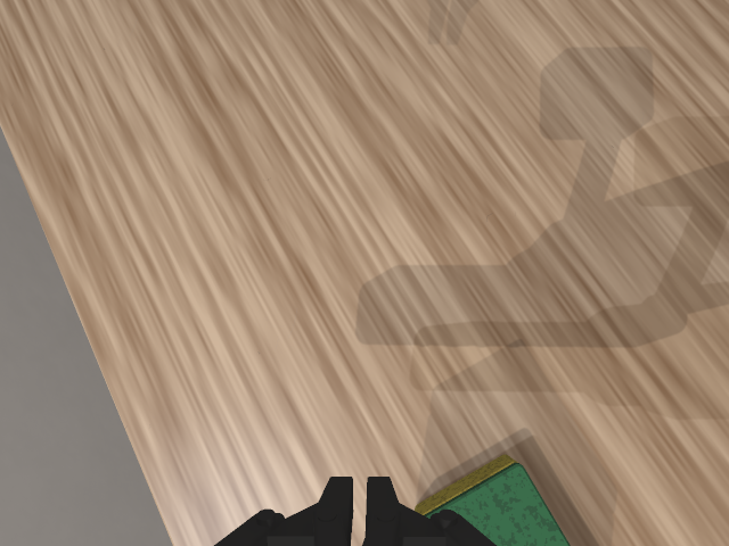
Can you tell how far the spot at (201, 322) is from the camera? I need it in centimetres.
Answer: Relative to the camera, the spot at (201, 322) sits at a depth of 27 centimetres.
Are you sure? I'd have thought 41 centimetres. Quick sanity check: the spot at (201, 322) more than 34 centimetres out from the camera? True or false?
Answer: False
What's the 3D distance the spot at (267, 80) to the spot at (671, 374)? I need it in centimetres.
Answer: Going straight from the spot at (267, 80) to the spot at (671, 374) covers 31 centimetres.
